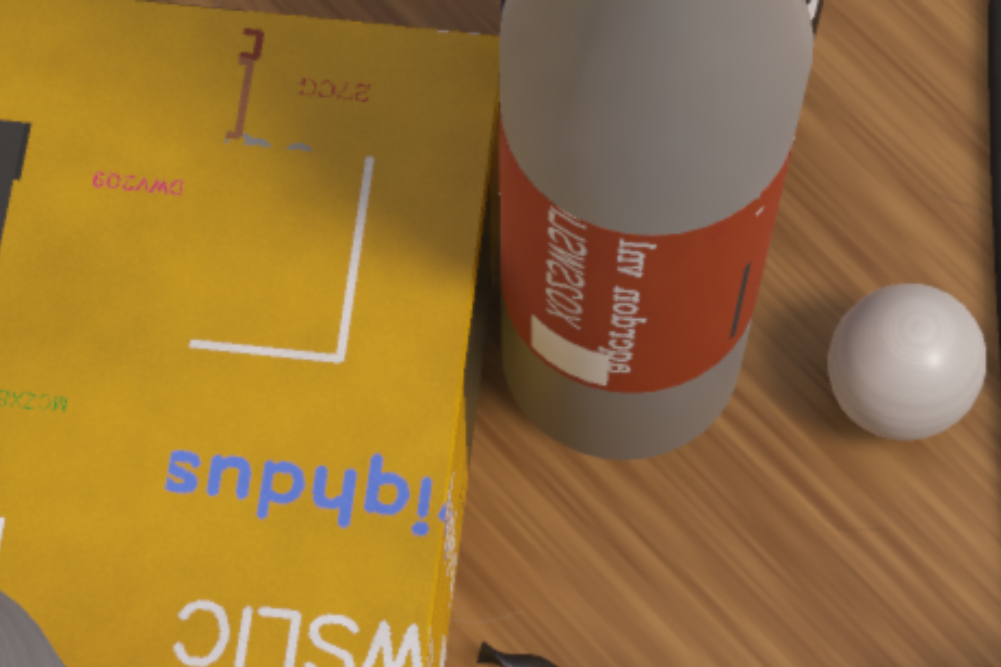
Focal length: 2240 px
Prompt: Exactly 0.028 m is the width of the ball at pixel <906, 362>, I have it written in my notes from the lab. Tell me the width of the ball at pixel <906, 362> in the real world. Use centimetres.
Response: 2.8 cm

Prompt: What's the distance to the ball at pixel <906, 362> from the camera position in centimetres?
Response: 40.1 cm

